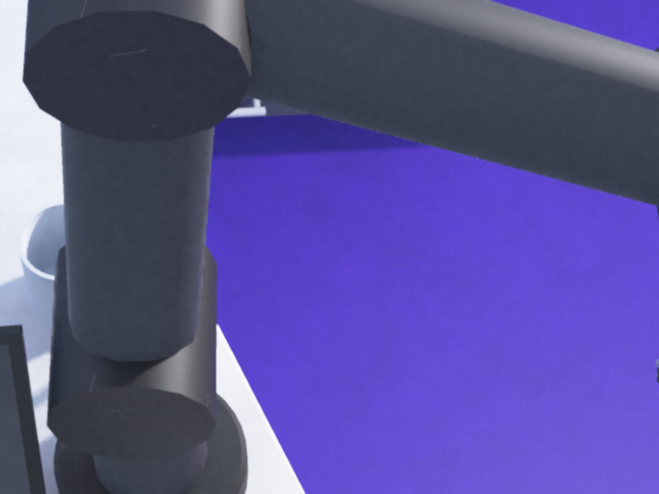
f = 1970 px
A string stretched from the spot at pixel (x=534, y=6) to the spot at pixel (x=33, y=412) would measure 165.9 centimeters.
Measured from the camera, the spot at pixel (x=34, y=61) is 86.4 centimeters away.
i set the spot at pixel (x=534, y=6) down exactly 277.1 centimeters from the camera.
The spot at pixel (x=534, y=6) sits 277.1 centimeters from the camera.
